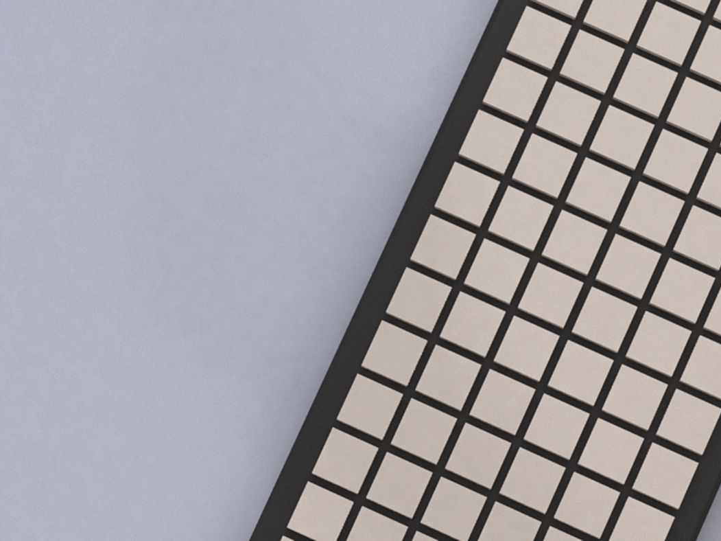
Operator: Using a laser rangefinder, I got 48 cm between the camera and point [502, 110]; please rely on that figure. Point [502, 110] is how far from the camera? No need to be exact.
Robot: 48 cm.
